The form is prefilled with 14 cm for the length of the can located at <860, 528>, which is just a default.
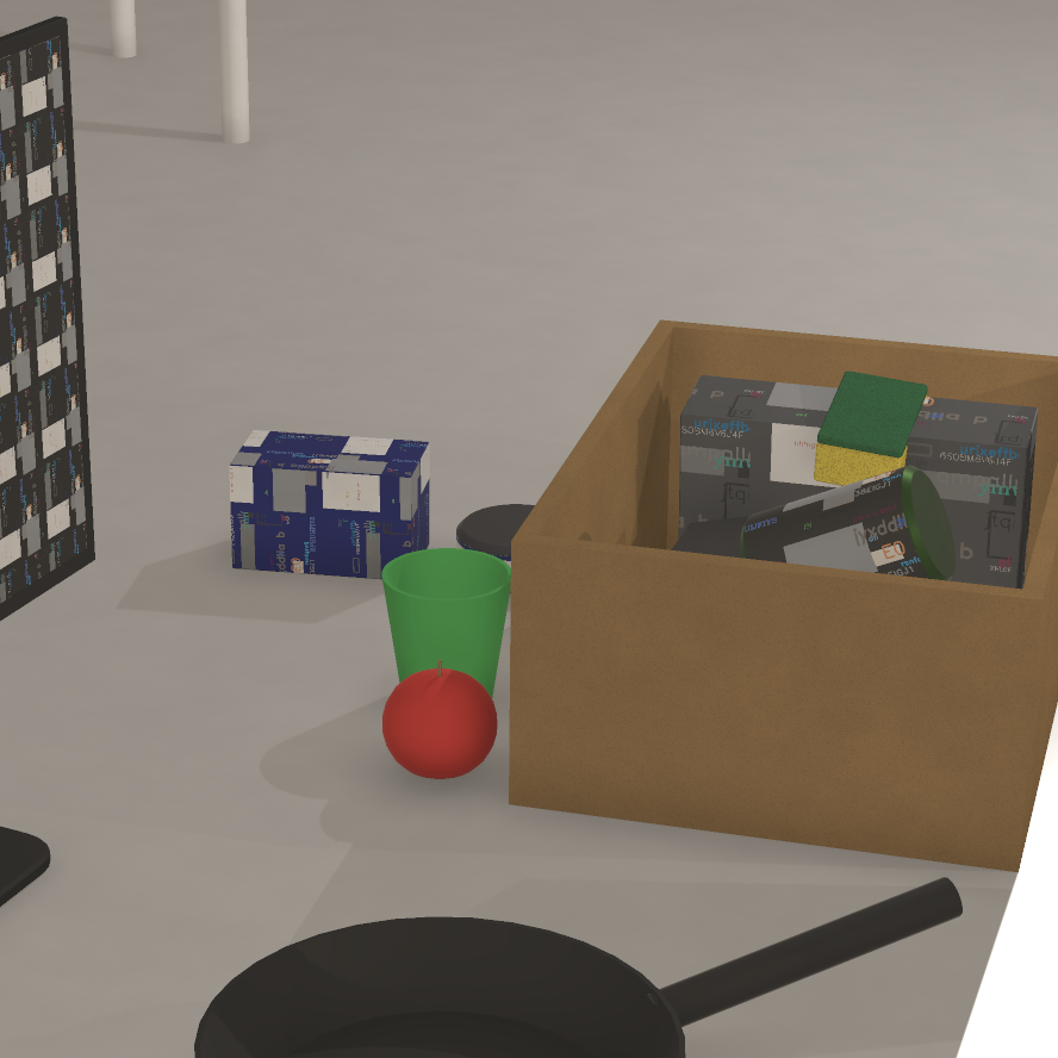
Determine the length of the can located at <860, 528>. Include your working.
Depth ~ 181.4 cm
Edges: (777, 506), (950, 525)
Apparent size = sqrt((950 - 777)**2 + (525 - 506)**2) = 174 px
Focal length ~ 3050 px
Real size = depth * apparent size / focal length = 181.4 * 174 / 3050 = 10.3 cm
